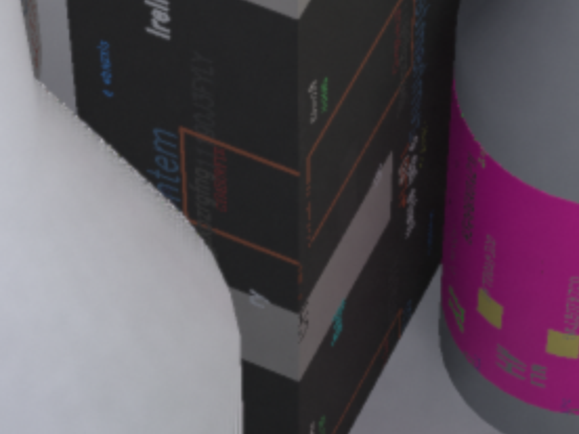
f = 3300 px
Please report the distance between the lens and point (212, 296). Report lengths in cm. Around 41.7 centimetres
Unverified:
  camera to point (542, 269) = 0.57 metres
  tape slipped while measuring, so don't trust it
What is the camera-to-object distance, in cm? Around 57.8 centimetres
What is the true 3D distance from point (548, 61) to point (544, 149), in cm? Around 1.6 centimetres
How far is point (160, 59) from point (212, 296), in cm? Around 10.5 centimetres
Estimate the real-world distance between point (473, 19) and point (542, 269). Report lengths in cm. Around 4.9 centimetres
